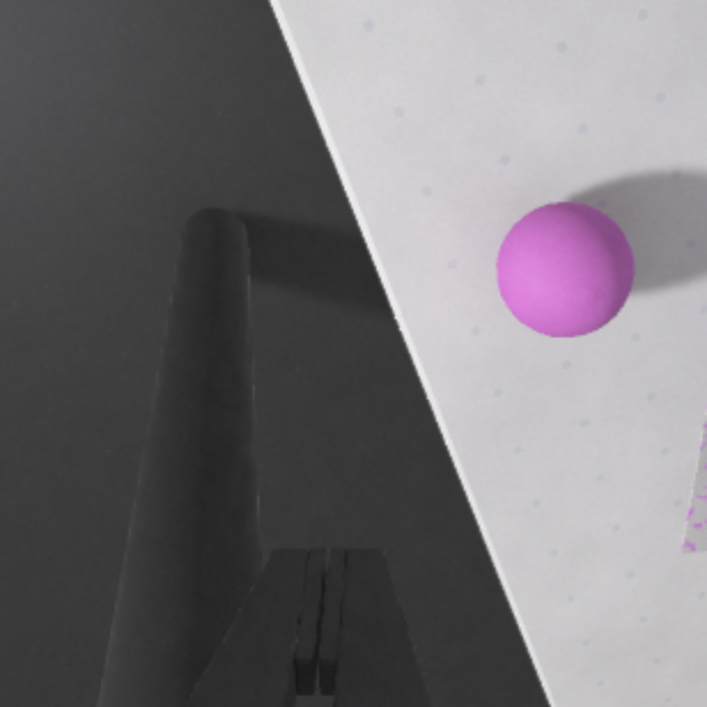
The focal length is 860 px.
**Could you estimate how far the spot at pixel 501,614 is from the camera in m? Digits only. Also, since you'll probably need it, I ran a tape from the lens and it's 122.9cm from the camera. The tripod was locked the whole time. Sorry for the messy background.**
1.229

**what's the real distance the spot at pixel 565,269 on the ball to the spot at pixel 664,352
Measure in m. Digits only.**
0.068

